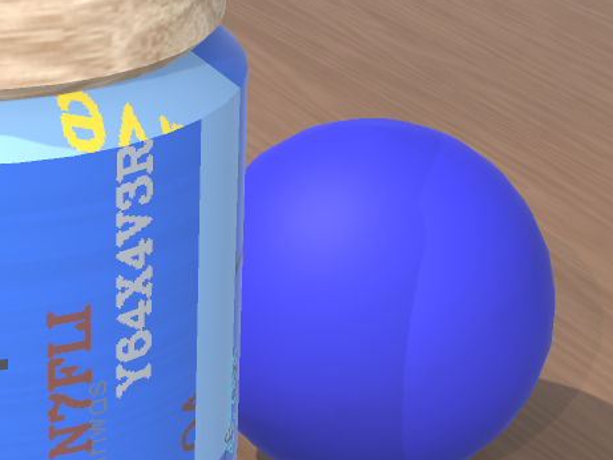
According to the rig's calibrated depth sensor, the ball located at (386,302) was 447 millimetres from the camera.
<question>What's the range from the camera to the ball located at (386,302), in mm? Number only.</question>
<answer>447</answer>
